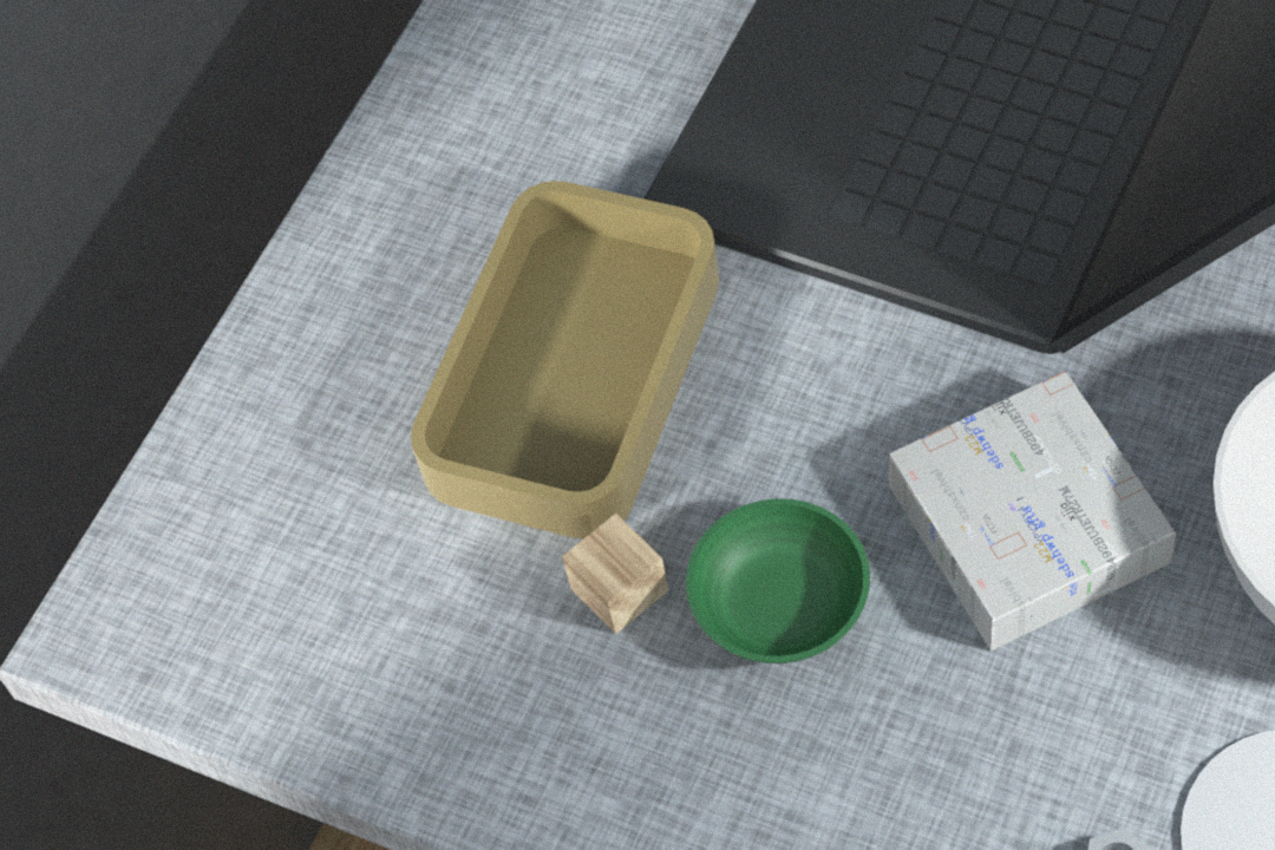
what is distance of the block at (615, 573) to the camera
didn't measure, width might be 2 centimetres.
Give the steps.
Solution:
Real size ≈ 3.9 cm
Opposite edges: (582, 600), (649, 546)
Size in pixels = √((649 - 582)² + (600 - 546)²) = 86 px
Focal length ≈ 2510 px
Distance from the camera = focal length · real size / size in pixels = 2510 · 3.9 / 86 = 113.8 cm
